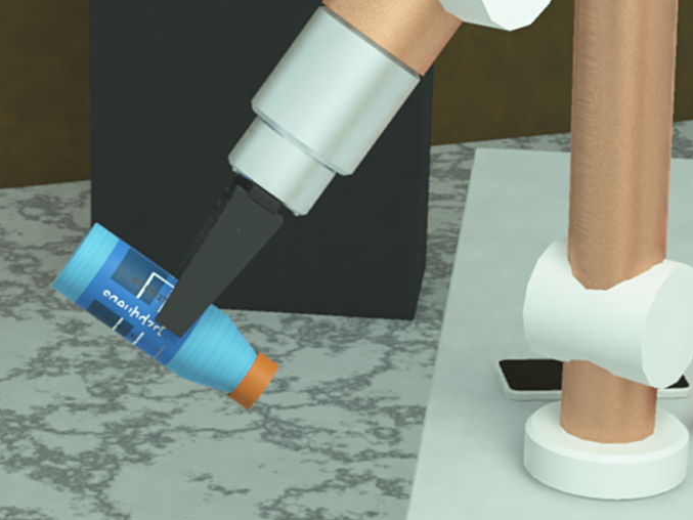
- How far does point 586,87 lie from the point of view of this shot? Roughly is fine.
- 1.7 m
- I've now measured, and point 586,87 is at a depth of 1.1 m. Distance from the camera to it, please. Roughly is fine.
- 1.1 m
